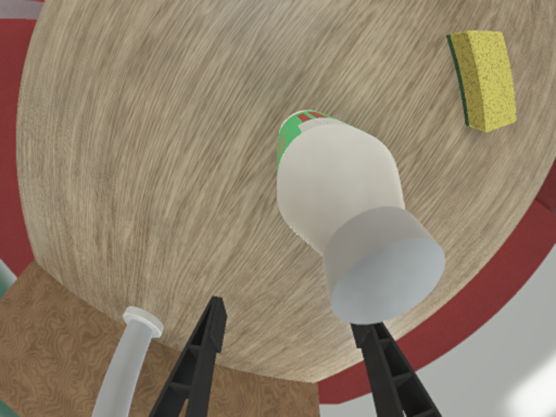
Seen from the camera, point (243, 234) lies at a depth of 245 mm.
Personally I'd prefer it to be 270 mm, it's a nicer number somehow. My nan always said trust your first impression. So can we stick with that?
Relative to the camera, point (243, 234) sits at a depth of 245 mm.
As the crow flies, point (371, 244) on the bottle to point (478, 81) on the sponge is 234 mm.
